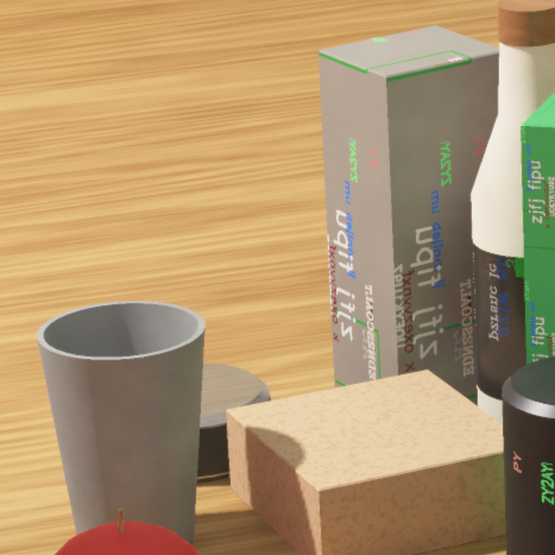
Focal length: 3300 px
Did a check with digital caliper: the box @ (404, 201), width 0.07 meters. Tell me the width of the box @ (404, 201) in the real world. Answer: 0.07 meters
